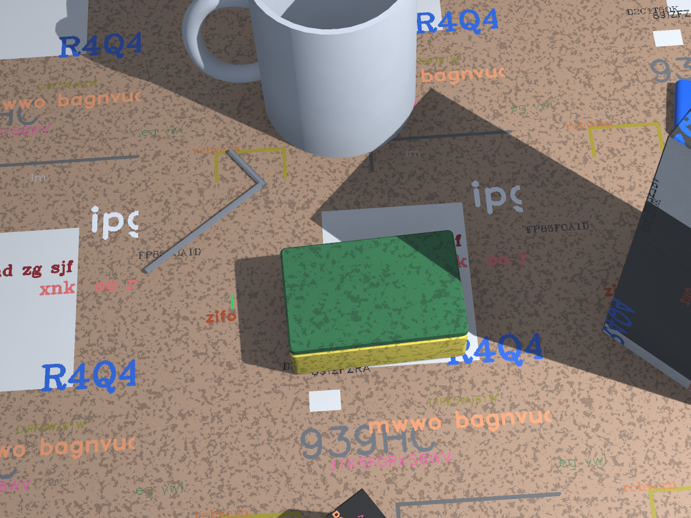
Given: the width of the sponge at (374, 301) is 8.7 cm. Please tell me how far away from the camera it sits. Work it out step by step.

Physical size = 8.7 cm (given)
Opposite edges: (285, 311), (462, 292)
Size in pixels = √((462 − 285)² + (311 − 292)²) = 178 px
Focal length ≈ 1320 px
Distance from the camera = focal length × physical size ÷ size in pixels = 1320 × 8.7 ÷ 178 = 64.5 cm
